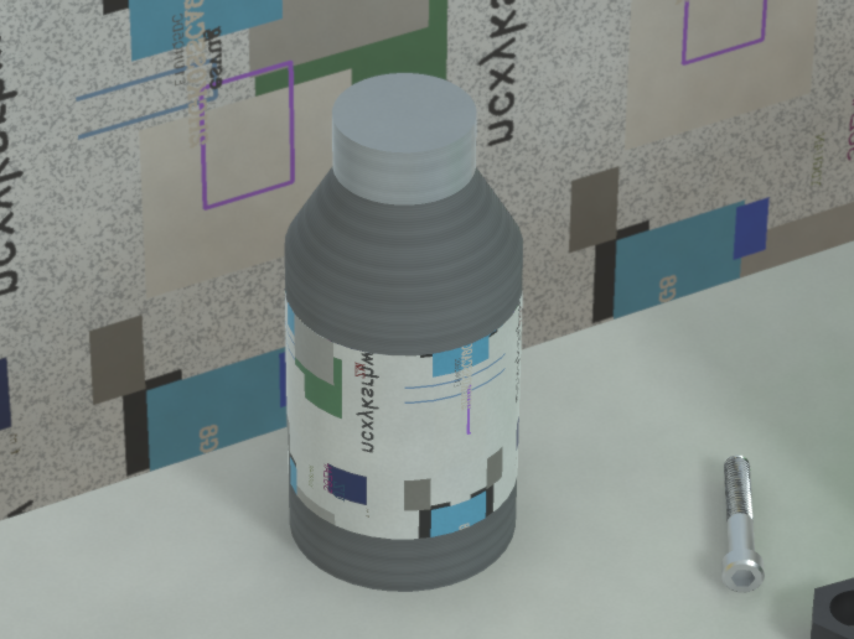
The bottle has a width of 50 millimeters.
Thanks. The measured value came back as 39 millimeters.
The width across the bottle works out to 39 millimeters.
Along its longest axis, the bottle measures 90 millimeters.
